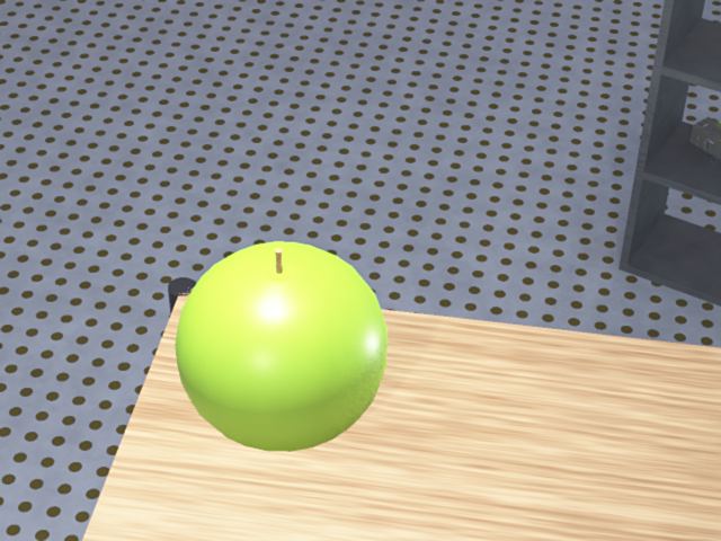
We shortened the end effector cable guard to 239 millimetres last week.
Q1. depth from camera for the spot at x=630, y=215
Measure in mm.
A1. Around 2535 millimeters.

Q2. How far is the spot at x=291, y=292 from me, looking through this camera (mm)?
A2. Around 500 millimeters.

